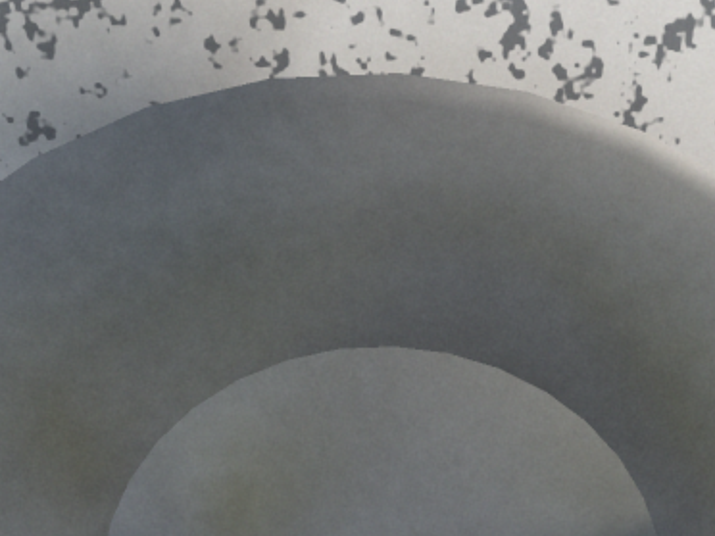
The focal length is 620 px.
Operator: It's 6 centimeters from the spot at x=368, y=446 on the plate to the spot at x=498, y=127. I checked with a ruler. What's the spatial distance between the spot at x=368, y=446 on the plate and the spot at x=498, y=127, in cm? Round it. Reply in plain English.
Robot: The direct distance between the spot at x=368, y=446 on the plate and the spot at x=498, y=127 works out to 6 centimeters.
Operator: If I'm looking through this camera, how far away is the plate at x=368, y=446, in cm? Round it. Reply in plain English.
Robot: The plate at x=368, y=446 is at a depth of 11 centimeters.
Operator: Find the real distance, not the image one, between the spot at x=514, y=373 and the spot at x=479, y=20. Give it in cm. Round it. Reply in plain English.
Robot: A string stretched from the spot at x=514, y=373 to the spot at x=479, y=20 would measure 6 centimeters.
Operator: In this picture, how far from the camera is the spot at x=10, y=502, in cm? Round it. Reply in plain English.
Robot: Measured from the camera, the spot at x=10, y=502 is 11 centimeters away.
